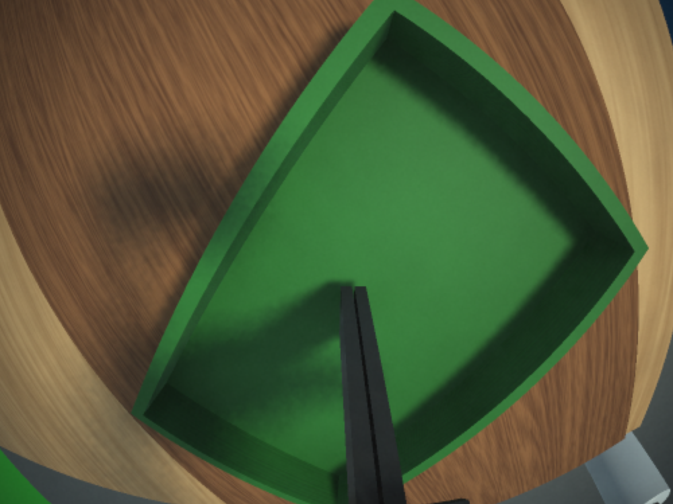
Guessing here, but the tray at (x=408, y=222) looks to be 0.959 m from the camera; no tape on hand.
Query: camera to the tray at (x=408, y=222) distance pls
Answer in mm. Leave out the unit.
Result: 122
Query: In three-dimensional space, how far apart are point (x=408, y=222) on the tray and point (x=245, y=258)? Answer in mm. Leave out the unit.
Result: 66
